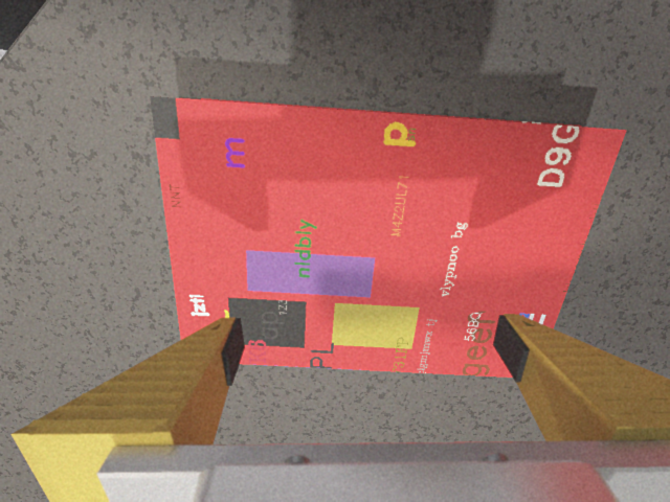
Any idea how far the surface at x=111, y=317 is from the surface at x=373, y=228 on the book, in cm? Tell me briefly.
Straight line: 15.1 cm.
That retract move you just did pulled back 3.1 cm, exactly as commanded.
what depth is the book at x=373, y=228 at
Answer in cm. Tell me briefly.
14.4 cm or so.
